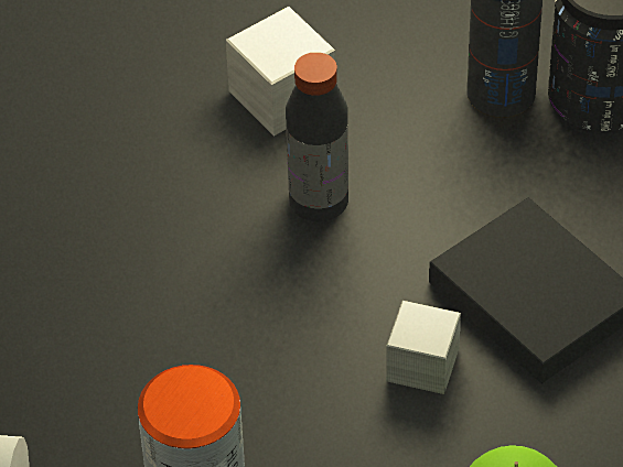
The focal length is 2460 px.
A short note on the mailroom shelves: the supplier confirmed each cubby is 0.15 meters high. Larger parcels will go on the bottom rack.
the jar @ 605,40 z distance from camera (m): 1.8
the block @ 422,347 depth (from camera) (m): 1.7
